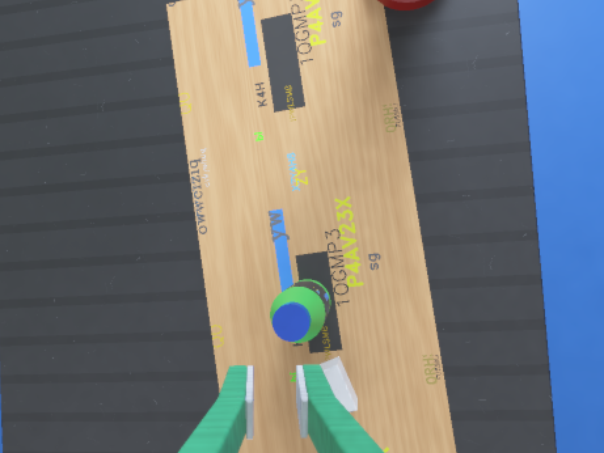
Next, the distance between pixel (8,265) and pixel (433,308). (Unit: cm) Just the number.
47.9

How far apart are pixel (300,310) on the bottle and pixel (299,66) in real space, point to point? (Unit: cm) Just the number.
27.3

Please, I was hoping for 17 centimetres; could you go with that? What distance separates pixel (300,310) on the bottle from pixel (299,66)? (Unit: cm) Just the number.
27.3

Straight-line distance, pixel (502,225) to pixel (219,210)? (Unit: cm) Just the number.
28.9

